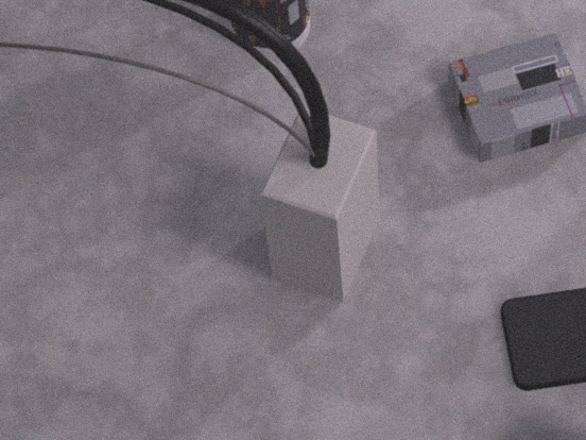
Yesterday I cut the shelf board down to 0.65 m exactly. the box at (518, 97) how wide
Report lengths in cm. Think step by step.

Distance: about 150.7 cm
Opposite edges: (460, 113), (576, 80)
Size in the image = sqrt((576 - 460)^2 + (113 - 80)^2) = 121 px
Focal length: about 1930 px
Physical size = distance * size in the image / focal length = 150.7 * 121 / 1930 = 9.4 cm
